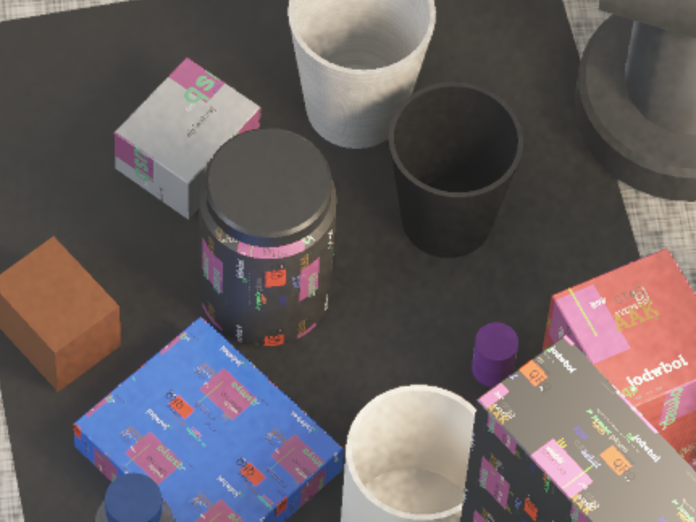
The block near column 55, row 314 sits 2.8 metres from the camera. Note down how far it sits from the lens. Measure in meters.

Based on your figure, 2.8 metres.

